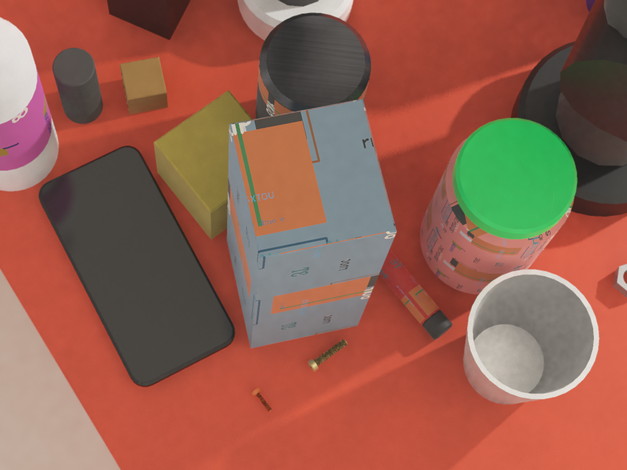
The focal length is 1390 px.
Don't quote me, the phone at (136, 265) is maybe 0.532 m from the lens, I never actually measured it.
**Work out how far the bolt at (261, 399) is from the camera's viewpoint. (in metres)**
0.875 m

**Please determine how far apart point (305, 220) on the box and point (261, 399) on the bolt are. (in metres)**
0.213 m

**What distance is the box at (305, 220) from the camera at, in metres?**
0.696 m

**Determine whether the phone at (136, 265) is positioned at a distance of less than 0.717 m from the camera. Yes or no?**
No

